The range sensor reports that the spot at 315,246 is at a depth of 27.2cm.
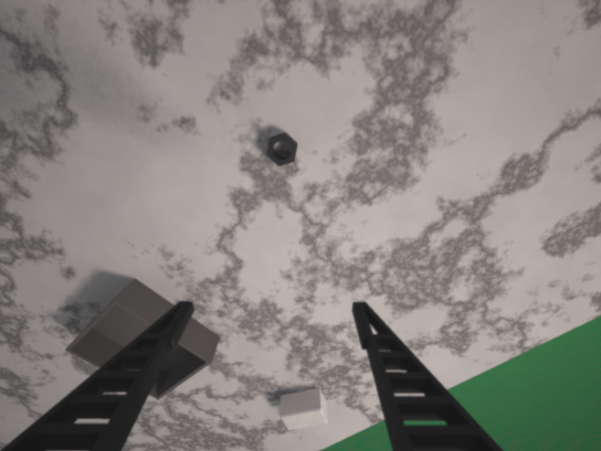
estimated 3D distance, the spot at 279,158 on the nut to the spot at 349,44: 9.8cm
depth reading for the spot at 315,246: 27.2cm
